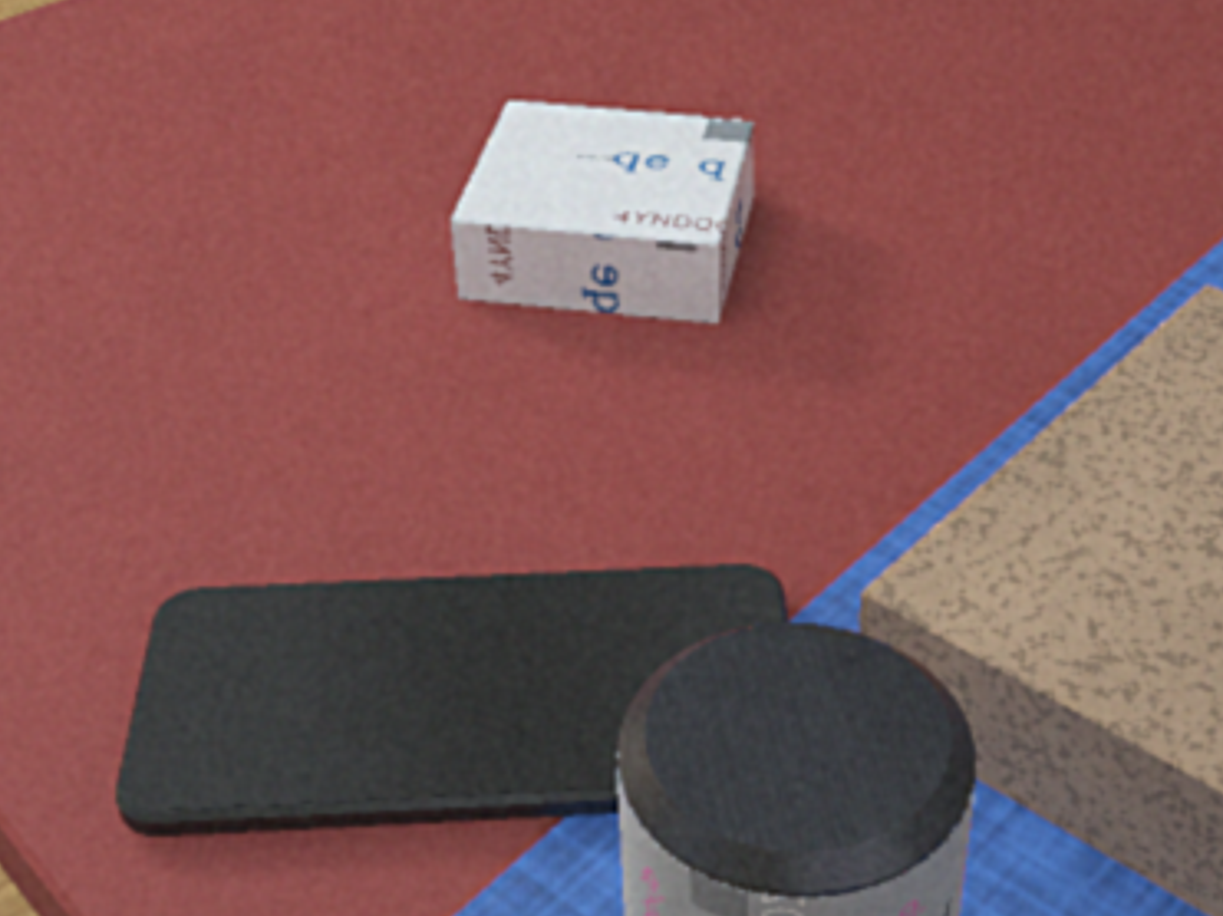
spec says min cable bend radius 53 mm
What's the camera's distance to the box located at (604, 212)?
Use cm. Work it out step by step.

Actual span ≈ 8.5 cm
Edge pixels: (461, 197), (744, 223)
Span in pixels = √((744 - 461)² + (223 - 197)²) = 284 px
Focal length ≈ 2020 px
Distance from the camera = focal length × actual span / span in pixels = 2020 × 8.5 / 284 = 60.5 cm
